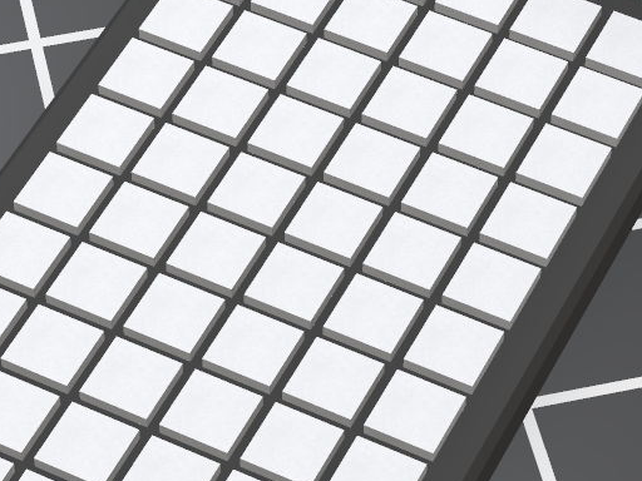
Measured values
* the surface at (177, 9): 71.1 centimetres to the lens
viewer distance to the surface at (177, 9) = 71.1 centimetres
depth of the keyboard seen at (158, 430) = 64.2 centimetres
